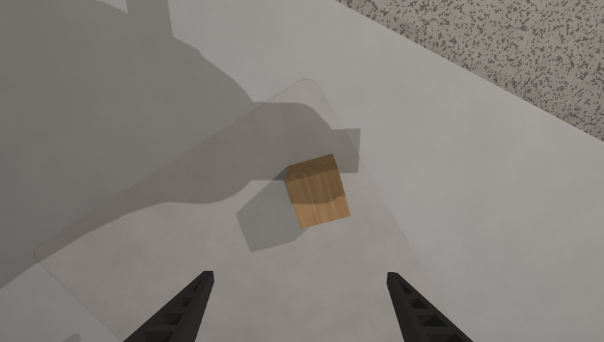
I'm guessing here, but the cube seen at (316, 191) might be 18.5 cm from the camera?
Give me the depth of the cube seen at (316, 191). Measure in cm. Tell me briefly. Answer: In camera coordinates, the cube seen at (316, 191) has a depth of 22.9 cm.
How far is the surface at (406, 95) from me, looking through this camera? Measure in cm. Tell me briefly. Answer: Measured from the camera, the surface at (406, 95) is 24.7 cm away.
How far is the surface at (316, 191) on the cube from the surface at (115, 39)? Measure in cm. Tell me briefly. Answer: From the surface at (316, 191) on the cube to the surface at (115, 39) it is 18.8 cm.
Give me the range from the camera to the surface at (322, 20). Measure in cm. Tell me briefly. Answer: Along the camera's viewing axis, the surface at (322, 20) is 22.9 cm out.
